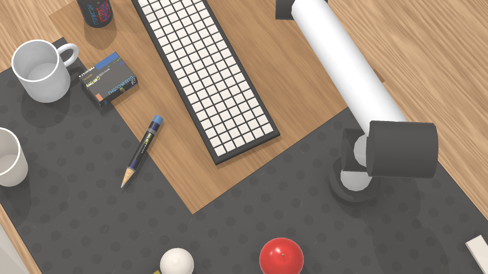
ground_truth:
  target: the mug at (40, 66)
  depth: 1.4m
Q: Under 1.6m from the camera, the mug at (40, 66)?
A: Yep.
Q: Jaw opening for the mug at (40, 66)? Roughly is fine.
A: 0.1m.
